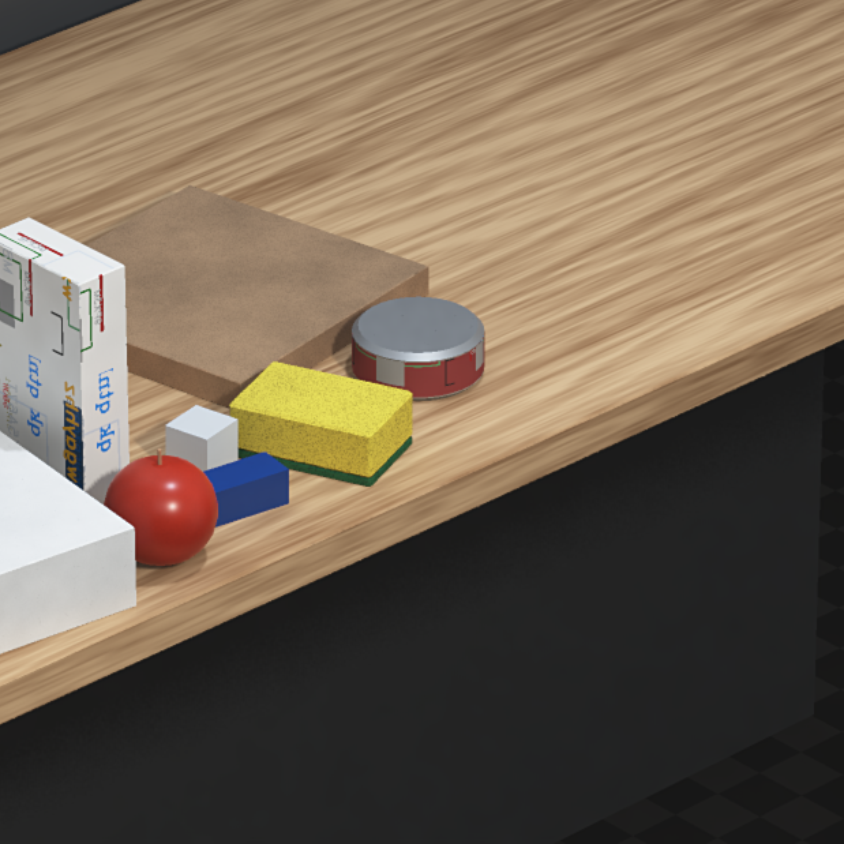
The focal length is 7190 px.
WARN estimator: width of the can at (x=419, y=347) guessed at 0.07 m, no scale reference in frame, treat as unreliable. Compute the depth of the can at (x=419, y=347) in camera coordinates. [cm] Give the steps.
Physical span ≈ 8.3 cm
Edge pixels: (352, 349), (483, 349)
Span in pixels = 483 - 352 = 131 px
Depth = focal length × physical span / span in pixels = 7190 × 8.3 / 131 = 455.5 cm
